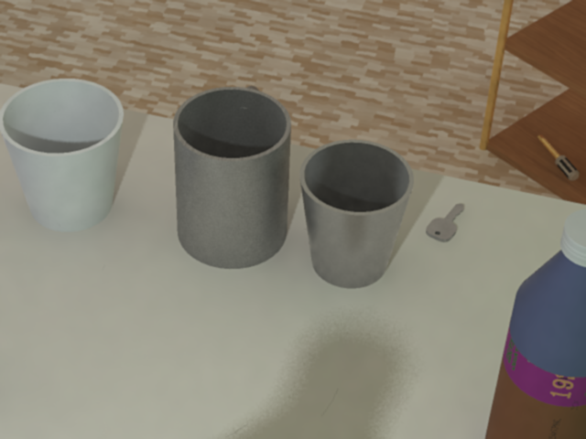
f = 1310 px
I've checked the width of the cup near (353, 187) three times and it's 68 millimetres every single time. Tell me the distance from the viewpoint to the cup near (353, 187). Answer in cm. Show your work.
Real size ~ 6.8 cm (as stated)
Endpoints: (302, 197), (399, 228)
Size in the image = sqrt((399 - 302)**2 + (228 - 197)**2) = 102 px
Distance from the camera = focal length * real size / size in the image = 1310 * 6.8 / 102 = 87.3 cm
